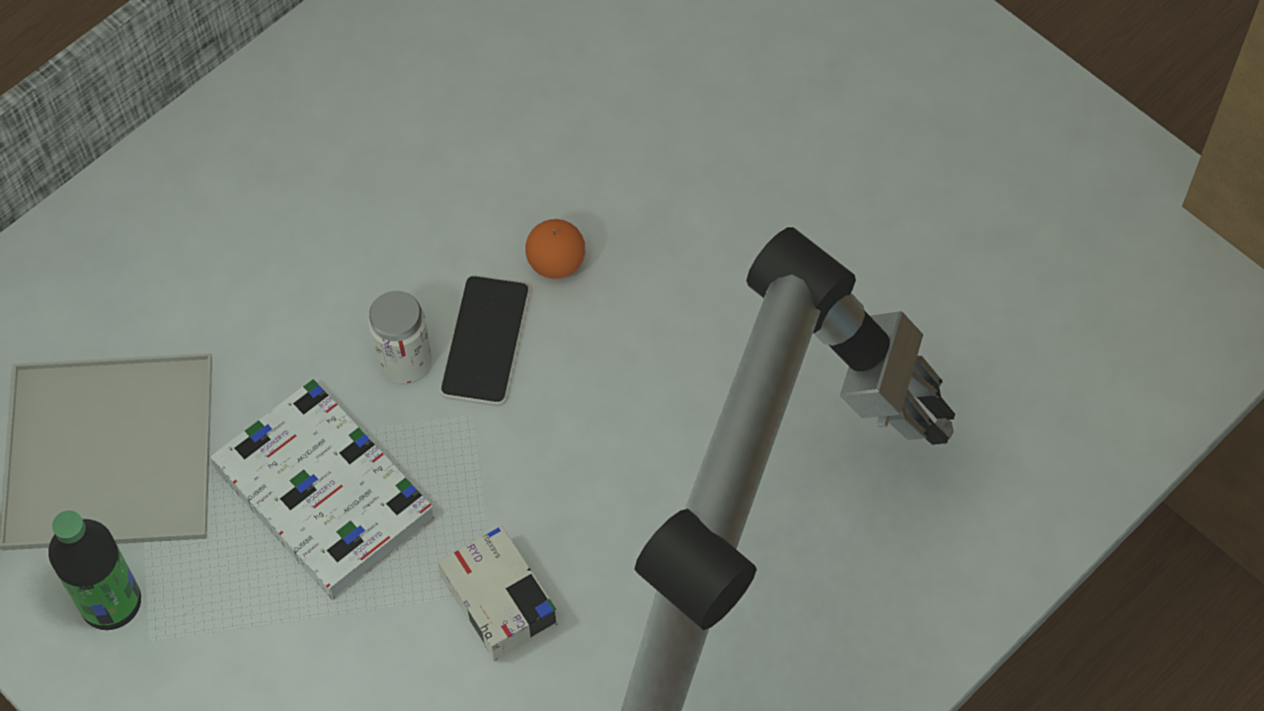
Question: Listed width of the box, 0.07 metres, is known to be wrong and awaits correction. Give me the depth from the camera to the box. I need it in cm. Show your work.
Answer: Physical span ~ 8.3 cm
Edge pixels: (464, 614), (532, 571)
Apparent span = sqrt((532 - 464)**2 + (614 - 571)**2) = 80 px
Focal length ~ 2320 px
Distance = focal length * physical span / apparent span = 2320 * 8.3 / 80 = 240.7 cm
